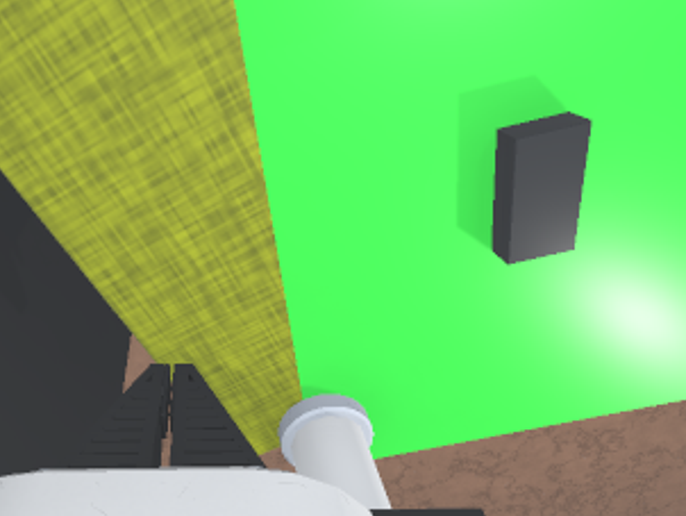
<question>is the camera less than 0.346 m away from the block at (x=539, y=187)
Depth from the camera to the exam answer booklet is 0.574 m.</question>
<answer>No.</answer>
